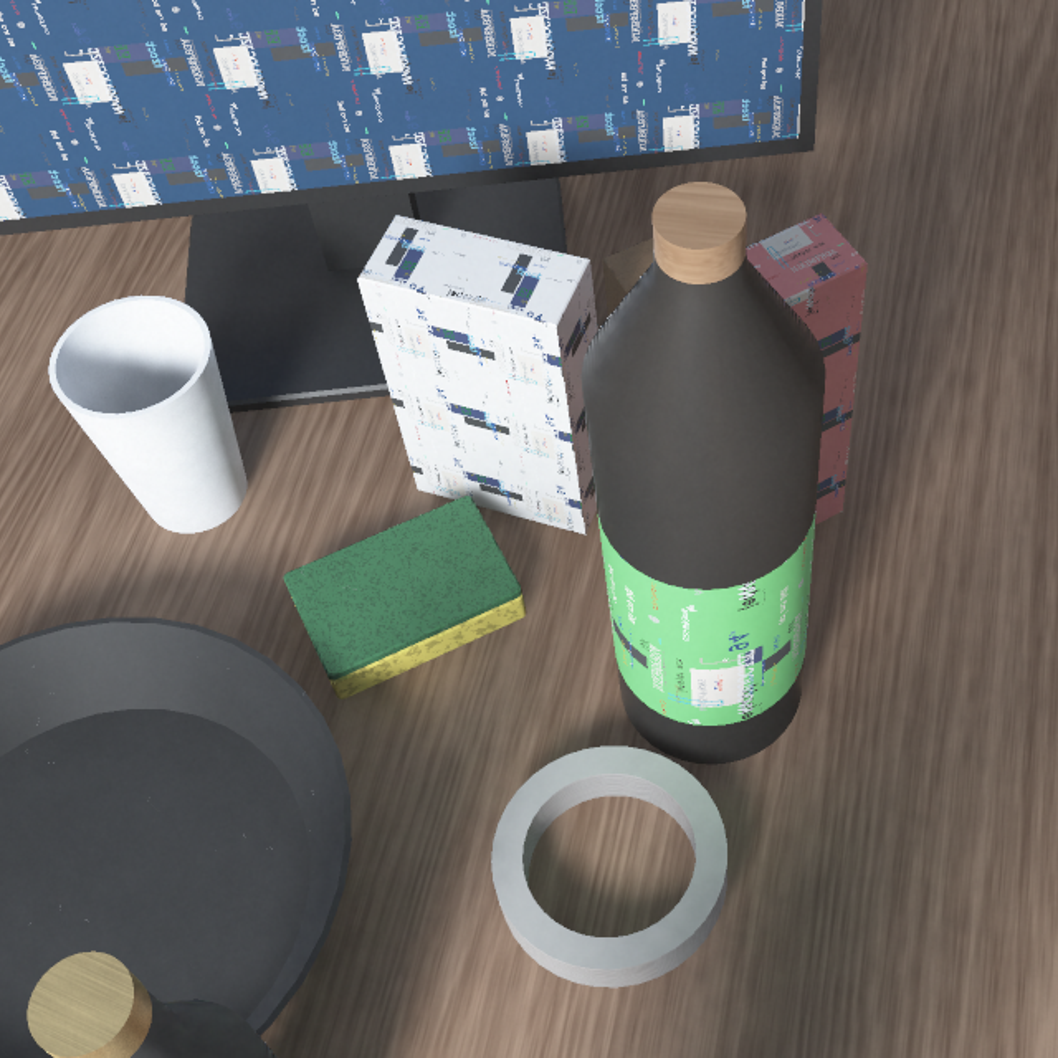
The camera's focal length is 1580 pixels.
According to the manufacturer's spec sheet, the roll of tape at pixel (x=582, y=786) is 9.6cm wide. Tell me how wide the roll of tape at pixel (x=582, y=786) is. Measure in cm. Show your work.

True size ≈ 9.6 cm (given)
Answer: 9.6 cm
